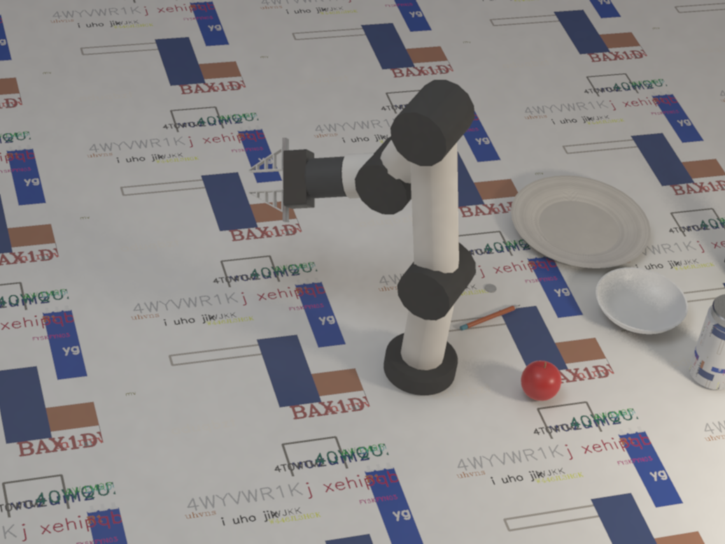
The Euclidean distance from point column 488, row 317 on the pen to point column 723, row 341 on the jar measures 1.2 feet.
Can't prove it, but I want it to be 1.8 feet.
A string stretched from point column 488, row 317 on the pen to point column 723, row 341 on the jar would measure 1.2 feet.
